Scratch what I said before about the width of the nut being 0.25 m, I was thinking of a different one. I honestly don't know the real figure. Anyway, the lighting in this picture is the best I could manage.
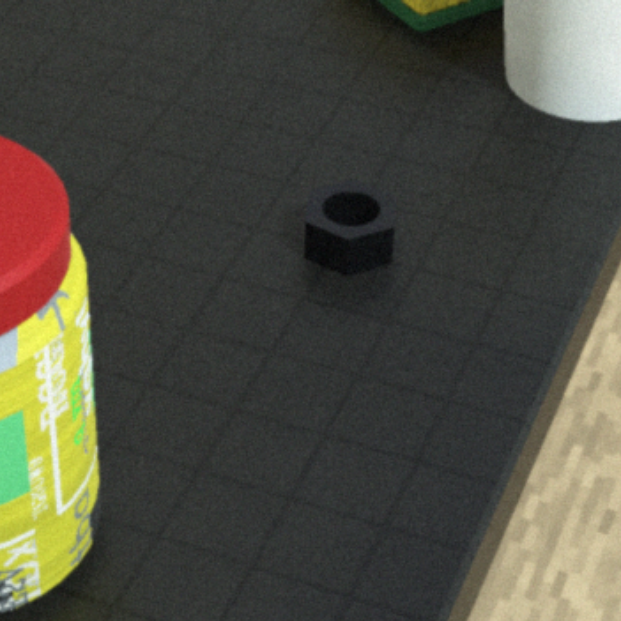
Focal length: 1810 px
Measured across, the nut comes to 0.025 m.
